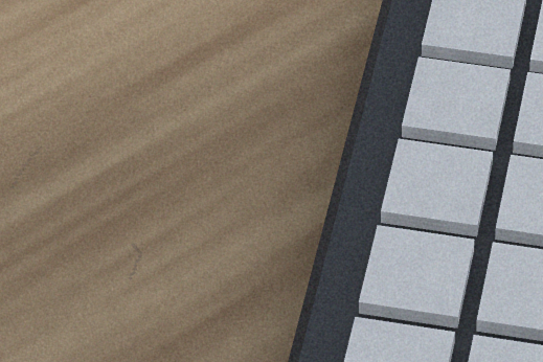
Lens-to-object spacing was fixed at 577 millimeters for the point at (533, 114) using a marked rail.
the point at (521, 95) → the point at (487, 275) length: 57 millimeters
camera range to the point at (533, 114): 577 millimeters
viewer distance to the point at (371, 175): 572 millimeters
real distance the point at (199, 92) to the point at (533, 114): 86 millimeters
